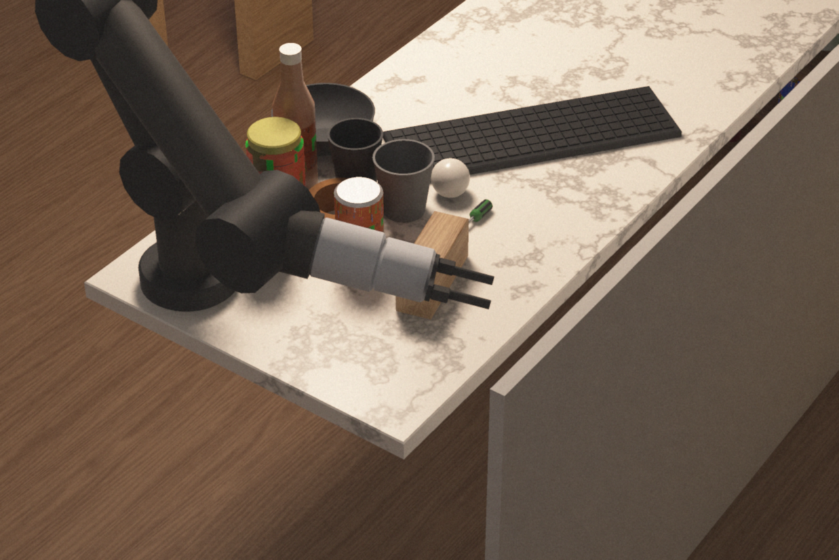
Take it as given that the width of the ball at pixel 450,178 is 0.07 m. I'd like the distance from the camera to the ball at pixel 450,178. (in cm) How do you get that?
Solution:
Real span ≈ 7.0 cm (your figure)
Opposite edges: (430, 178), (469, 178)
Span in the image = 469 - 430 = 39 px
Focal length ≈ 1820 px
Depth = focal length · real span / span in the image = 1820 · 7.0 / 39 = 326.7 cm
